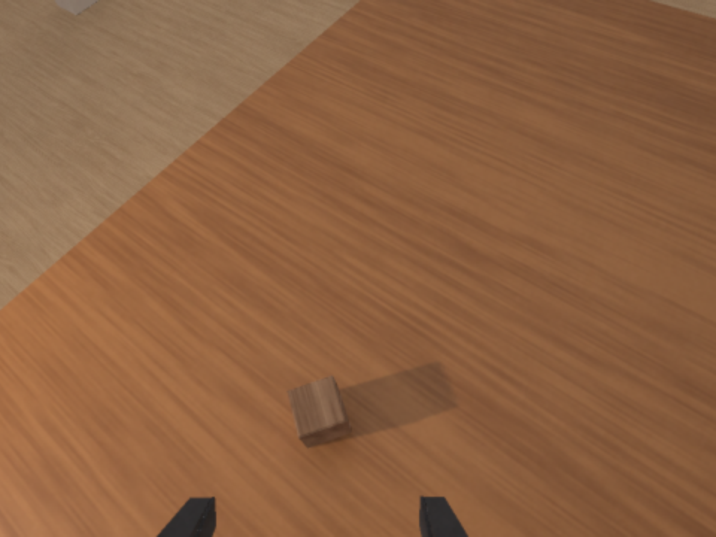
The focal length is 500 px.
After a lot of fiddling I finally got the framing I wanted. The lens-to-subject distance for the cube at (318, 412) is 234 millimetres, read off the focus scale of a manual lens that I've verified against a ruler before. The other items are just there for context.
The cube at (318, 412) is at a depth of 234 millimetres.
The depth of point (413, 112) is 359 millimetres.
